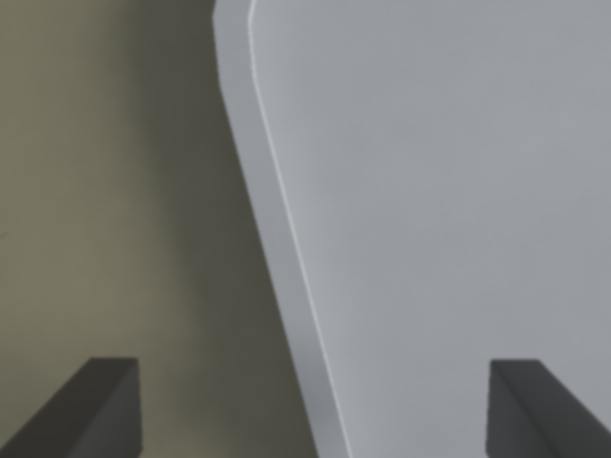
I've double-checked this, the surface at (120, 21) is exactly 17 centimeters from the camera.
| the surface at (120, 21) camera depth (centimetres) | 17 |
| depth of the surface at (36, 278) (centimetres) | 18.4 |
